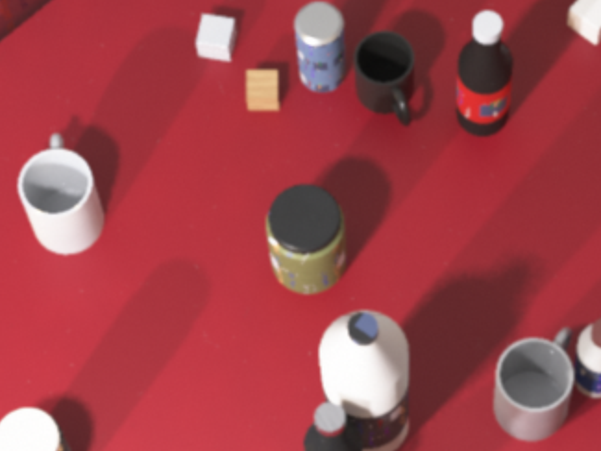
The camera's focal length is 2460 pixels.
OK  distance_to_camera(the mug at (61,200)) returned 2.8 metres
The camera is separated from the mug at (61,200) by 2.8 metres.
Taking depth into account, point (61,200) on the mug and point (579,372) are 0.6 metres apart.
